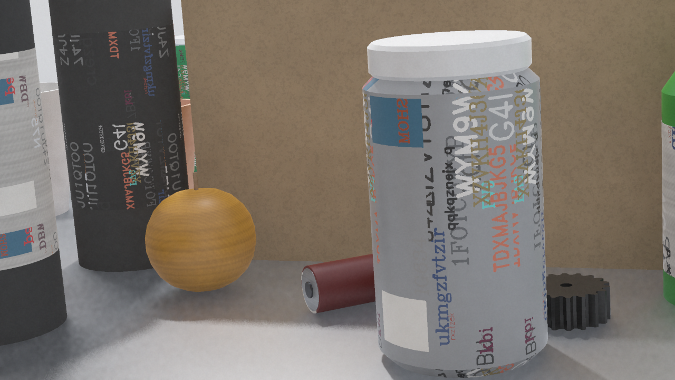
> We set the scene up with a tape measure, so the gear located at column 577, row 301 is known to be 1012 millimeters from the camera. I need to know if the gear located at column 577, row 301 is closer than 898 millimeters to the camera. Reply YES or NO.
NO
